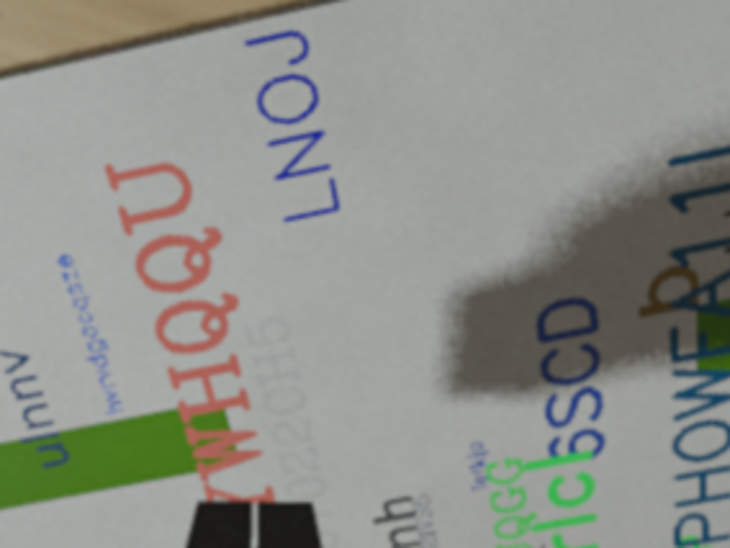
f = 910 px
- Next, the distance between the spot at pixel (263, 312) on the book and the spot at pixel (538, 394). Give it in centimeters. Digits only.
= 6
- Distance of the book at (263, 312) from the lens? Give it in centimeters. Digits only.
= 17.7
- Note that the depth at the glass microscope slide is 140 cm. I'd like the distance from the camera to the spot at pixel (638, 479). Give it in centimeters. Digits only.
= 19.9
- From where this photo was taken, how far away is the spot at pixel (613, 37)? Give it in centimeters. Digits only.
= 16.6
